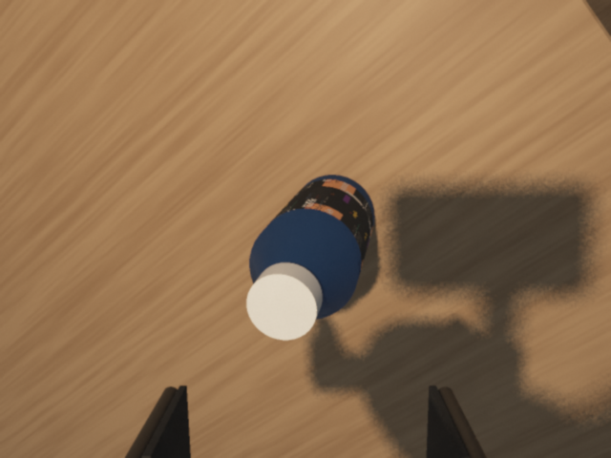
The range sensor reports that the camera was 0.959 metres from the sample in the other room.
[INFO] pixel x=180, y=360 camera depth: 0.409 metres.
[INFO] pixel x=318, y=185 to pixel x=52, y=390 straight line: 0.306 metres.
